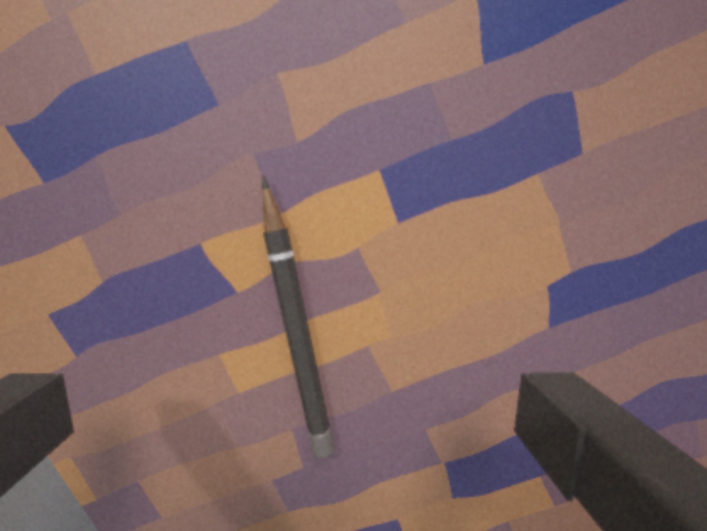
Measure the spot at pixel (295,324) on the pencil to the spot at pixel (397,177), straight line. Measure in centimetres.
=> 5.3
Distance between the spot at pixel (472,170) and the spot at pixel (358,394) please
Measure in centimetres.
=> 8
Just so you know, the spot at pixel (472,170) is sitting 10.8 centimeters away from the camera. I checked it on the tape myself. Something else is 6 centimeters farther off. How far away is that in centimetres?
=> 16.8
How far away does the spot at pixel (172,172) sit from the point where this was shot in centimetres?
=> 10.2
